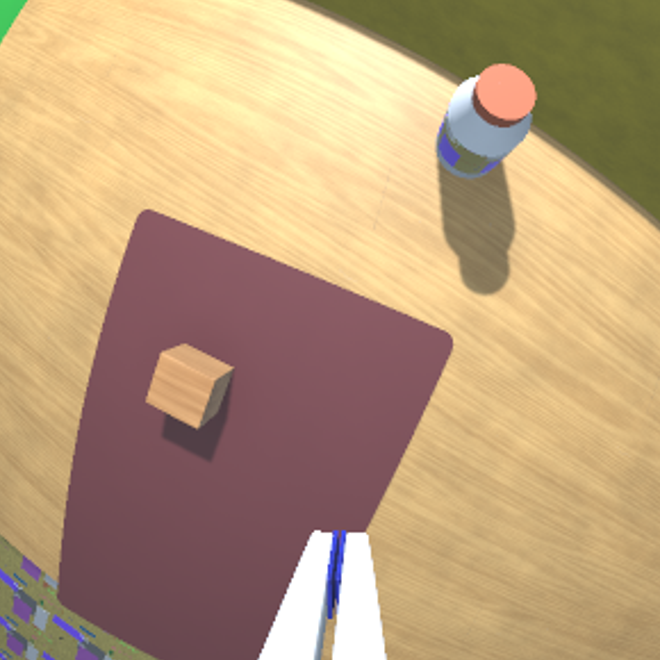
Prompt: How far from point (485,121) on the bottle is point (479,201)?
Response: That's roughly 0.1 metres.

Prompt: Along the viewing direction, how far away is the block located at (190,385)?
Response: The camera is 0.299 metres from the block located at (190,385).

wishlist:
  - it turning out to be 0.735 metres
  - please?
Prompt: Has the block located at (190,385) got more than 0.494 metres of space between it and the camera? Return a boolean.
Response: false

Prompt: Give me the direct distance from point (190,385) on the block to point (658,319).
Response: About 0.346 metres apart.

